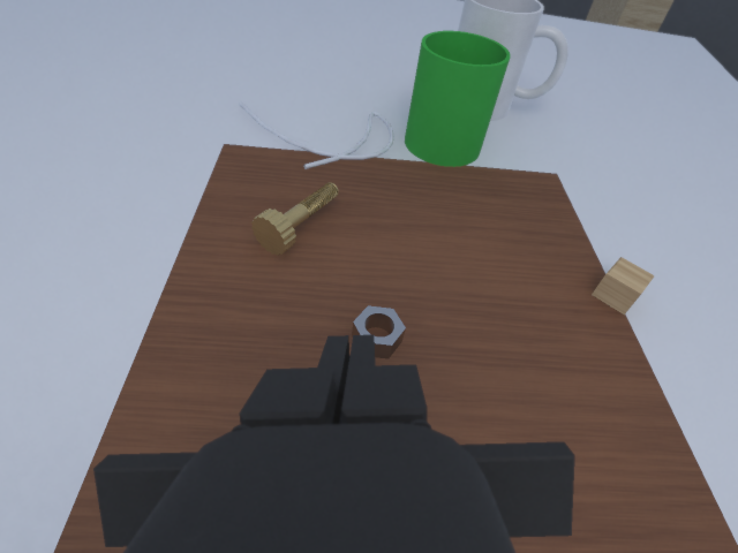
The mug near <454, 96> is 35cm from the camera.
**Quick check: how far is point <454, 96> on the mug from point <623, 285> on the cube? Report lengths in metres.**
0.183 m.

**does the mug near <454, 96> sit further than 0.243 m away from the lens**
Yep.

